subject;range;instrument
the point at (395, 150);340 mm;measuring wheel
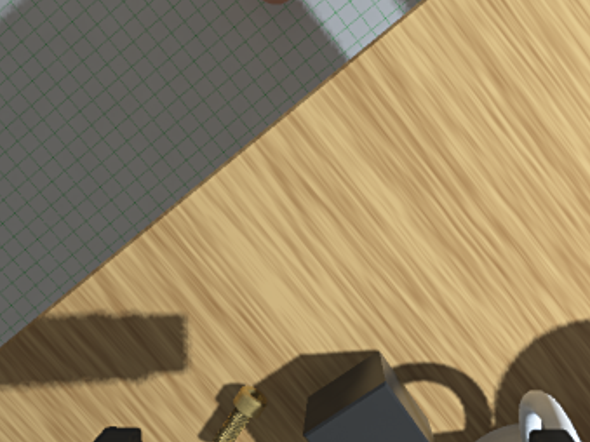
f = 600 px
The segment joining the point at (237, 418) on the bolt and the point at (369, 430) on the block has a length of 85 mm.
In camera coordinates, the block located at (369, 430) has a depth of 305 mm.
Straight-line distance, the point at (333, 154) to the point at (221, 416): 171 mm.
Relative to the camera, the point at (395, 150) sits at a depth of 340 mm.
